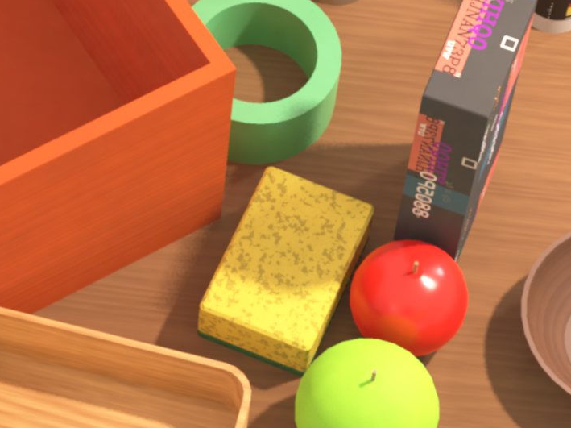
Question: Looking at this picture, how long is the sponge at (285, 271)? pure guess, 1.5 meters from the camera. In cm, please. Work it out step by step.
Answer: Distance from the camera ~ 182.5 cm
Edges: (246, 355), (323, 186)
Span in pixels = sqrt((323 - 246)**2 + (355 - 186)**2) = 186 px
Focal length ~ 3000 px
Actual span = distance from the camera * span in pixels / focal length = 182.5 * 186 / 3000 = 11.3 cm
